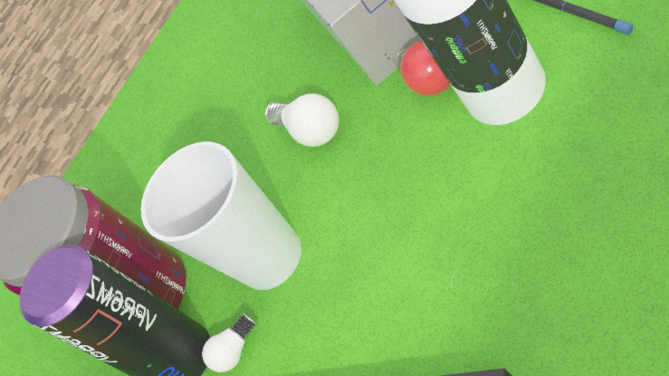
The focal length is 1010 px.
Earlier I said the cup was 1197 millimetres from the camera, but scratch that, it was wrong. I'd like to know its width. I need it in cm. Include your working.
Distance from the camera ≈ 64.3 cm
Endpoints: (202, 262), (248, 175)
Apparent size = sqrt((248 - 202)^2 + (262 - 175)^2) = 98 px
Actual size = distance from the camera * apparent size / focal length = 64.3 * 98 / 1010 = 6.2 cm
